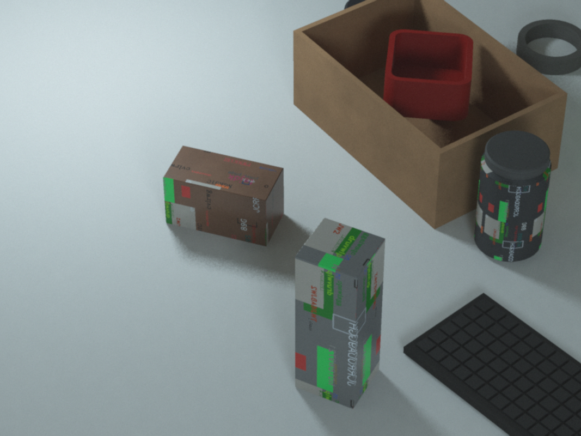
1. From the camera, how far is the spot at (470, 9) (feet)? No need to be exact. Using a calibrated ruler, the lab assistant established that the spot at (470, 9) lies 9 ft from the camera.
9 ft
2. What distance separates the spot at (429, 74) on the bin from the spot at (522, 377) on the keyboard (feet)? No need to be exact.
2 ft
